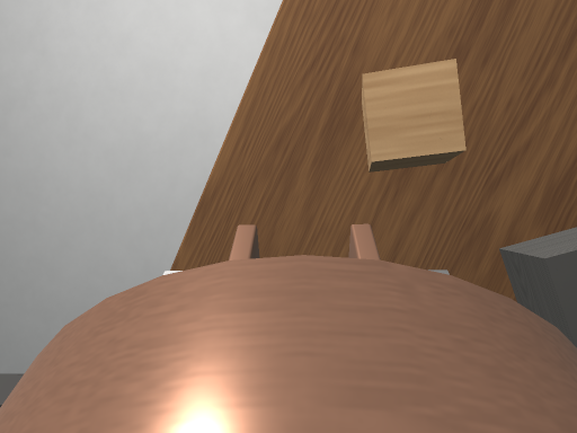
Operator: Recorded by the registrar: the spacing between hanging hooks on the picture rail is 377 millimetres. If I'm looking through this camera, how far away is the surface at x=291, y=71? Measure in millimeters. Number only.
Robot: 255
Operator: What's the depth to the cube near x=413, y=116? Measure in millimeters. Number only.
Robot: 196
